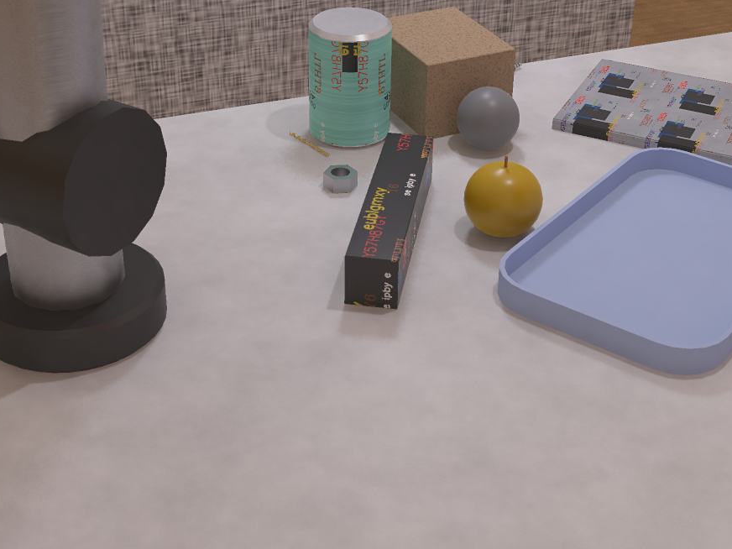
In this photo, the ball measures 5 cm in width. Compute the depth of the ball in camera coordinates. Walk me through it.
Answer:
Actual size = 5.0 cm (given)
Edge pixels: (460, 132), (515, 104)
Apparent size = sqrt((515 - 460)**2 + (132 - 104)**2) = 62 px
Focal length ~ 1320 px
Depth = focal length * actual size / apparent size = 1320 * 5.0 / 62 = 106.5 cm
